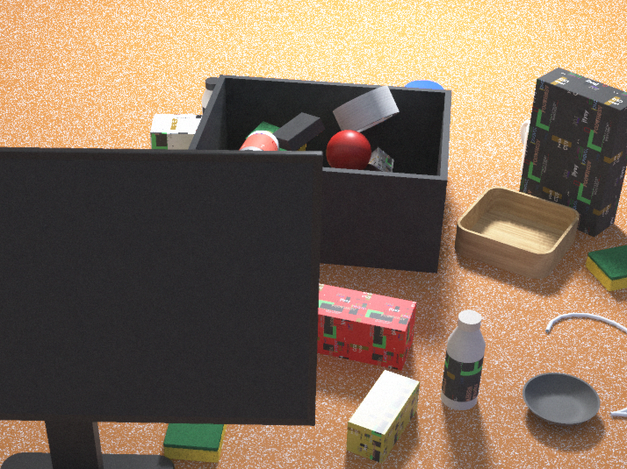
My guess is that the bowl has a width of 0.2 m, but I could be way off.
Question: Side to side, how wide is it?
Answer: 0.1 m

